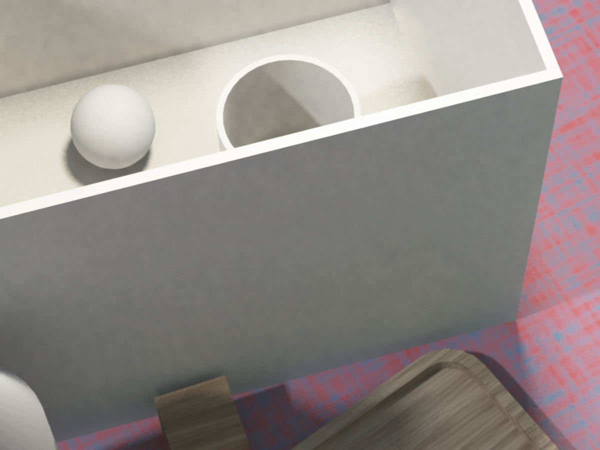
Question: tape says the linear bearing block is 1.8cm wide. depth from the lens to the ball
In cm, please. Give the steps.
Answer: Actual span ~ 4.2 cm
Opposite edges: (70, 126), (155, 126)
Apparent span = 155 - 70 = 85 px
Focal length ~ 1850 px
Depth = focal length * actual span / apparent span = 1850 * 4.2 / 85 = 91.4 cm
